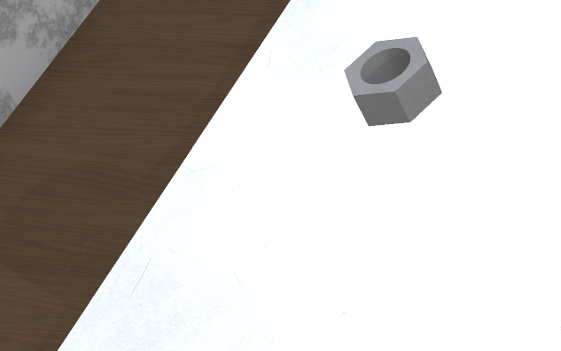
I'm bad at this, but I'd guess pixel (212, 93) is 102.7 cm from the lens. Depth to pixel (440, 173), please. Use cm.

48.1

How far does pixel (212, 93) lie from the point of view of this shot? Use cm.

158.4

